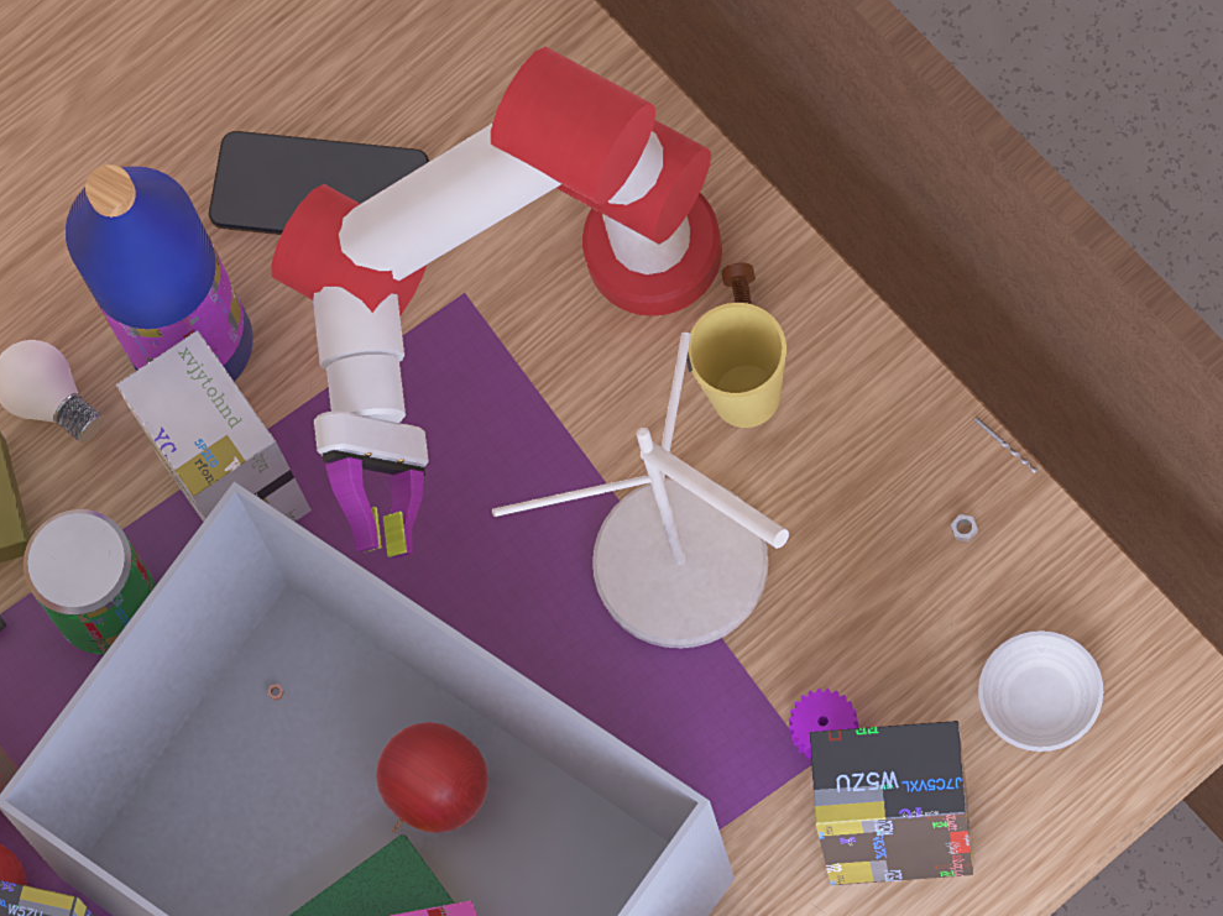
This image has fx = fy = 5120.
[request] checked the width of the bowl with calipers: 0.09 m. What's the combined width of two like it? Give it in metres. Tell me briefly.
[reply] That would be 0.18 m.
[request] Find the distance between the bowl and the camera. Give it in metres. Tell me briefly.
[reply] The depth is 3.75 m.
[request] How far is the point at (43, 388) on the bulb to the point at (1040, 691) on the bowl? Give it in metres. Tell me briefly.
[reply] It comes to 0.78 m.
